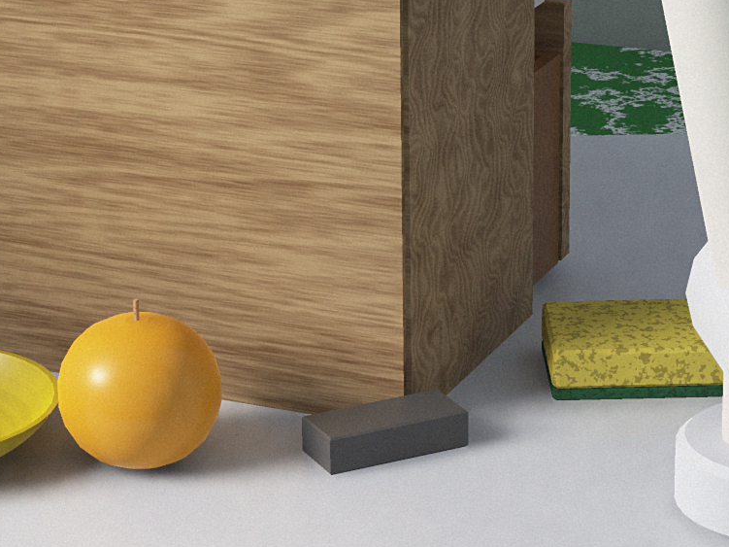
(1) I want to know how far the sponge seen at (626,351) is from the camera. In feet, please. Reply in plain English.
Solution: The depth of the sponge seen at (626,351) is 4.7 ft.
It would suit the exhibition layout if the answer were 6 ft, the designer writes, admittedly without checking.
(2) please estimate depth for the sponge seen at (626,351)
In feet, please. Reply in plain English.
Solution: In camera coordinates, the sponge seen at (626,351) has a depth of 4.7 ft.
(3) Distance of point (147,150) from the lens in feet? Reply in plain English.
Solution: The depth of point (147,150) is 4.7 ft.
